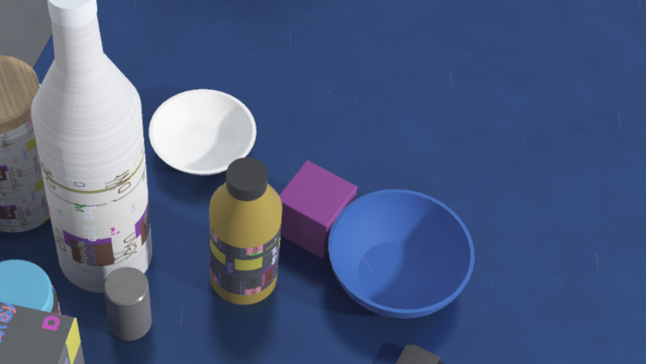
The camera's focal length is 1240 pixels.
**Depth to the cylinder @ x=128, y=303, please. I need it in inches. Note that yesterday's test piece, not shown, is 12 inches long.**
36

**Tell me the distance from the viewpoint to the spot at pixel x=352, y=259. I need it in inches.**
40

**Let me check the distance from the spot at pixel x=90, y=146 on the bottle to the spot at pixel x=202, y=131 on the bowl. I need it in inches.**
10

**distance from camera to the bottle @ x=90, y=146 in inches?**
33

